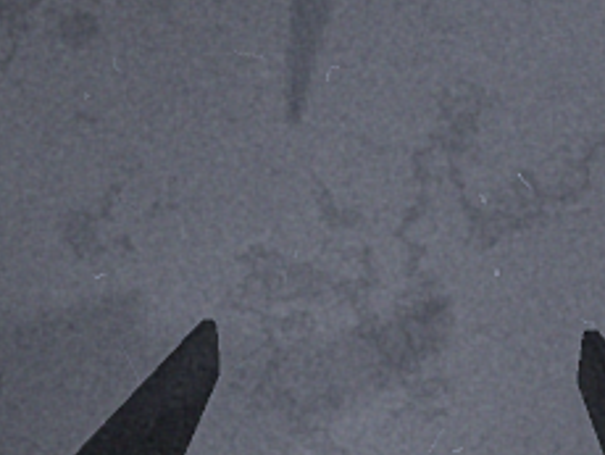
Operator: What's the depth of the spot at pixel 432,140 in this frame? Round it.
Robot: 18 cm.
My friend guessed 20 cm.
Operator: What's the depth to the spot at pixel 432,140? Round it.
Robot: 18 cm.
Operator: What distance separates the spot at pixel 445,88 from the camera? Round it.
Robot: 18 cm.
